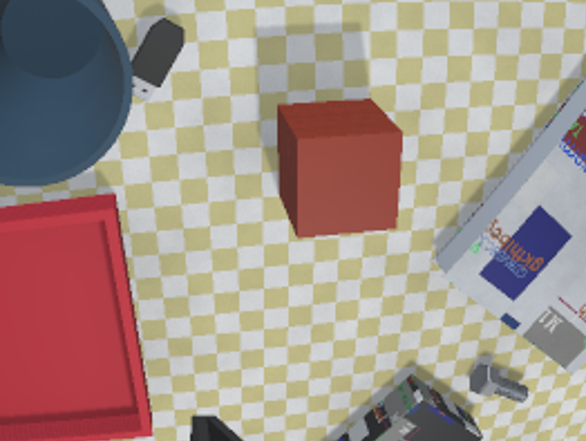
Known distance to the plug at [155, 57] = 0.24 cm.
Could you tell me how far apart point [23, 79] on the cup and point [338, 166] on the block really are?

14.5 cm.

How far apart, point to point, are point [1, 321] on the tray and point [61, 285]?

4.3 cm.

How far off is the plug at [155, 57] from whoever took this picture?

That 0.24 cm doesn't fit this picture. I'd estimate 30.7 cm.

